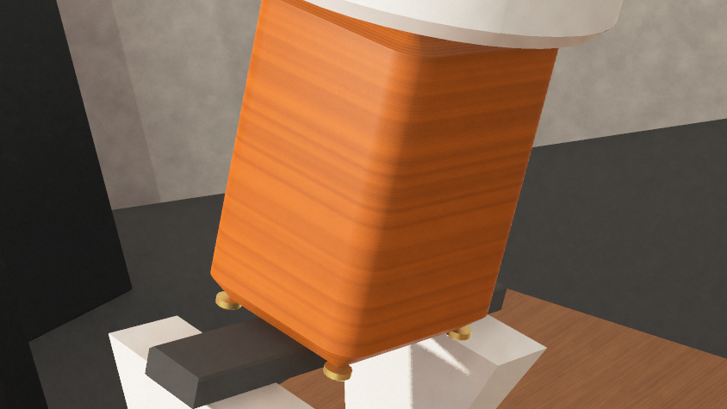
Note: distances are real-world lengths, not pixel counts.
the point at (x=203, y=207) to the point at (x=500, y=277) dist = 889 mm
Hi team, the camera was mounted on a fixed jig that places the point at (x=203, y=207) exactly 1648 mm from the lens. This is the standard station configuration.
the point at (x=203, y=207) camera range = 1648 mm
